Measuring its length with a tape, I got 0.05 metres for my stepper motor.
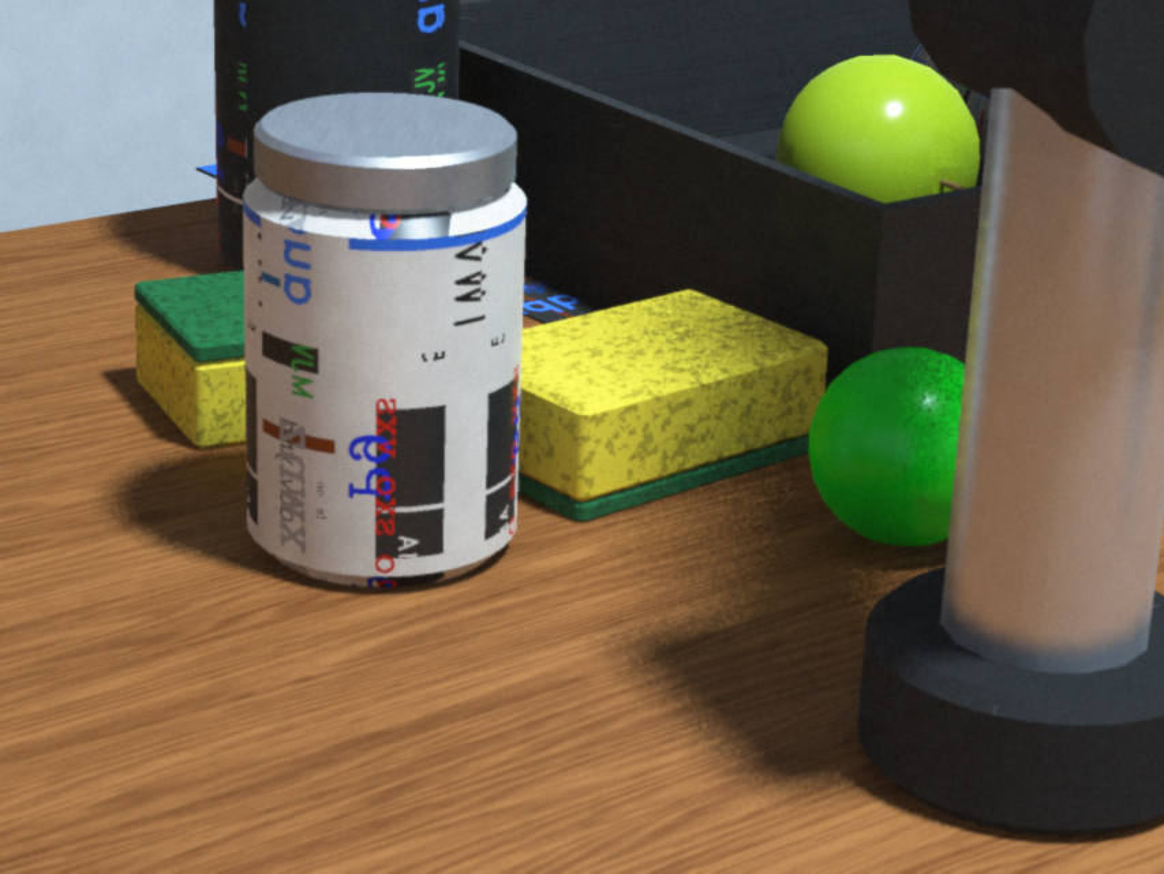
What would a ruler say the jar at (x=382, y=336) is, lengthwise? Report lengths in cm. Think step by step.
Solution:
Distance from the camera ≈ 71.7 cm
Edges: (384, 93), (384, 586)
Size in pixels = 586 − 93 = 493 px
Focal length ≈ 2640 px
Actual size = distance from the camera × size in pixels / focal length = 71.7 × 493 / 2640 = 13.4 cm
